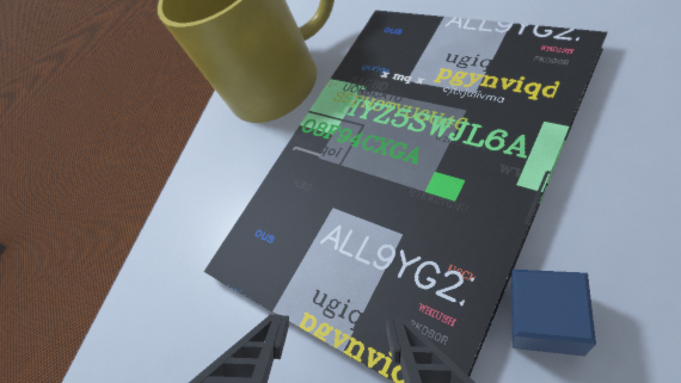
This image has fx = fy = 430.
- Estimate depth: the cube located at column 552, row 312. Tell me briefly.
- 160 millimeters from the camera.
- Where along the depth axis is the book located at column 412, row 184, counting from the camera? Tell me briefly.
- 222 millimeters, roughly.
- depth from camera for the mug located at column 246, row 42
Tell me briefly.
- That's 243 millimeters.
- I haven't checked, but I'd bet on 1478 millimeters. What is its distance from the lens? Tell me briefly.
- Estimated at 243 millimeters.
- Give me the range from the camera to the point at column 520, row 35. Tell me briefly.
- Roughly 251 millimeters.
